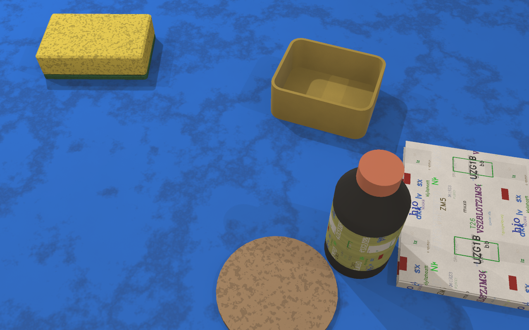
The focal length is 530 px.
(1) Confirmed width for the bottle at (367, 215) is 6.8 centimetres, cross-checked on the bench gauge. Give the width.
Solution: 6.8 centimetres
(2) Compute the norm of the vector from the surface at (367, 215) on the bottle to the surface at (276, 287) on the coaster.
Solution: about 13.8 centimetres
